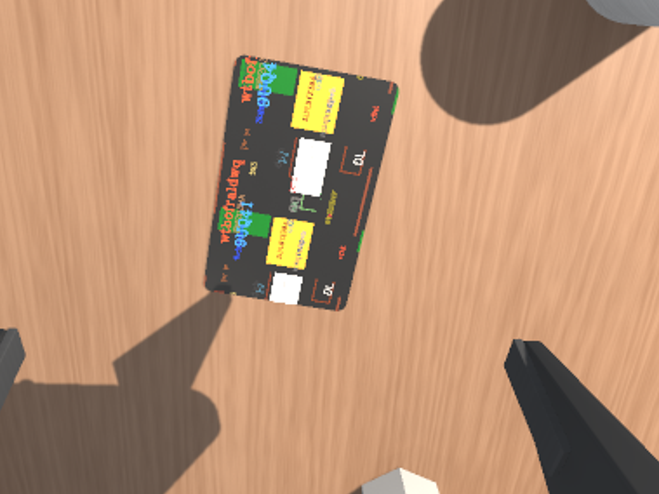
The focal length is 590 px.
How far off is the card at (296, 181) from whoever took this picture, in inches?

8 inches

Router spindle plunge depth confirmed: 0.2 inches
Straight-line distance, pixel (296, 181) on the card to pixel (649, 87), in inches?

4.6 inches

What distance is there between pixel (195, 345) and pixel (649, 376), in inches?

7.1 inches

